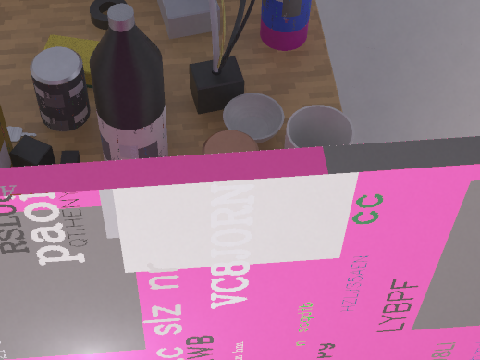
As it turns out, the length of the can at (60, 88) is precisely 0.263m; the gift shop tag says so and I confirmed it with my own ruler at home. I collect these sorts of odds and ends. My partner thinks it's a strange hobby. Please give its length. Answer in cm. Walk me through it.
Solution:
True span ~ 26.3 cm (given)
So the length is 26.3 cm.
